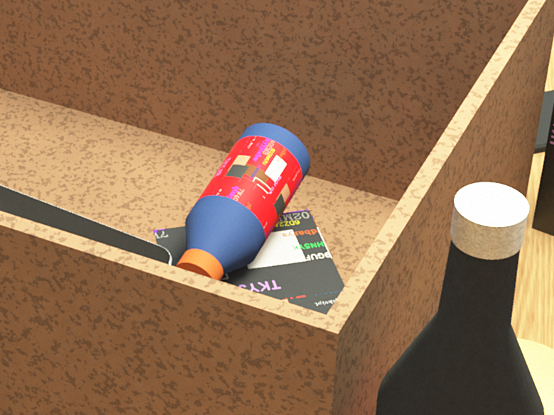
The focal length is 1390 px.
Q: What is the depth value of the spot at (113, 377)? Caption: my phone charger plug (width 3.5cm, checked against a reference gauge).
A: 70.8cm.
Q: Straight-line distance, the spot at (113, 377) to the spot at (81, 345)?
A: 2.3cm.
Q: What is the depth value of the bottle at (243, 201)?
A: 93.9cm.
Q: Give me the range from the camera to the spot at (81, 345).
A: 70.5cm.
